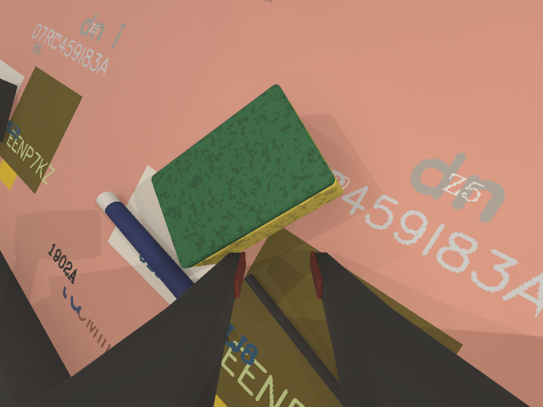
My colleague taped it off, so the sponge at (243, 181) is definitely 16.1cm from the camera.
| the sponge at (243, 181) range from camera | 16.1cm |
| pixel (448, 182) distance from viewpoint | 16cm |
